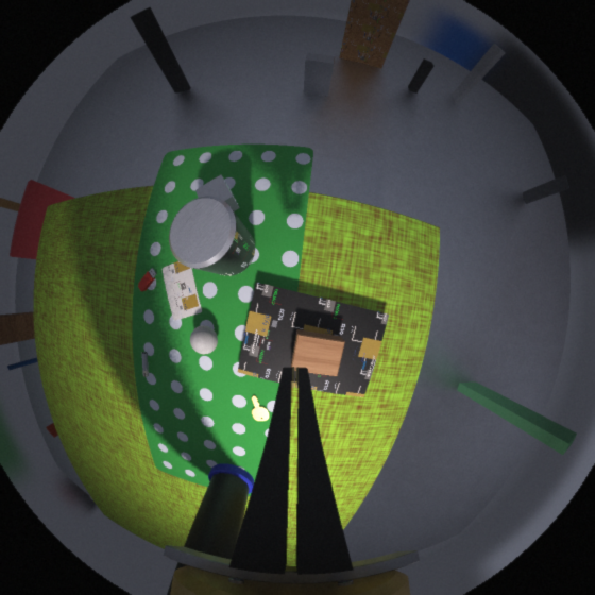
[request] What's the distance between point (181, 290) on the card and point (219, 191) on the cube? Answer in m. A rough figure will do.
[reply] 0.16 m
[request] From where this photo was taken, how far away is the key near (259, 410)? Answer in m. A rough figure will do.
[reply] 0.29 m
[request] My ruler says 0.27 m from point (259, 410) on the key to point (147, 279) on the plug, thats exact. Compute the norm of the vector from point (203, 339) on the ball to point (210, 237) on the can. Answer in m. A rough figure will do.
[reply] 0.14 m
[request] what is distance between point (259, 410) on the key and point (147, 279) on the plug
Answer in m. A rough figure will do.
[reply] 0.27 m
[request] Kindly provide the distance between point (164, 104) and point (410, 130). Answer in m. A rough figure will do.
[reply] 2.28 m
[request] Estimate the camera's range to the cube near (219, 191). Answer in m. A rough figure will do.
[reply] 0.24 m
